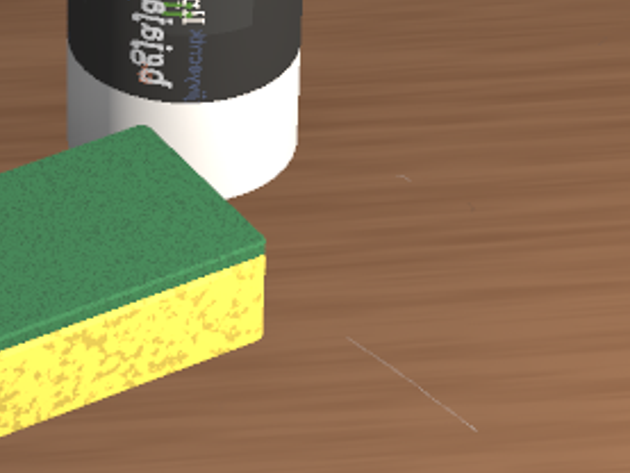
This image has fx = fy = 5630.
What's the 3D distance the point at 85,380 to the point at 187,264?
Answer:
0.05 m
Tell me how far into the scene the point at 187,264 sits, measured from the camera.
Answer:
1.73 m
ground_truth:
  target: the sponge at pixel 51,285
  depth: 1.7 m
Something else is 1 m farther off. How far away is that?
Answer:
2.7 m
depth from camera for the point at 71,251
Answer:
1.71 m
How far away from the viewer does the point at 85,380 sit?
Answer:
1.71 m
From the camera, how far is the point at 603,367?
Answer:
1.74 m
